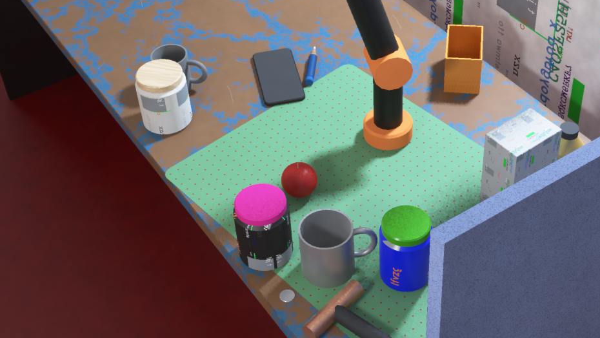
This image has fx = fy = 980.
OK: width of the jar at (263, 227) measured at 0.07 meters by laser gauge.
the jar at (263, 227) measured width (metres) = 0.07
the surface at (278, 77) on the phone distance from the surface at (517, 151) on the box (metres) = 0.48
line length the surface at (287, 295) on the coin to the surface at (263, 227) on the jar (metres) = 0.1
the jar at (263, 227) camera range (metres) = 1.23
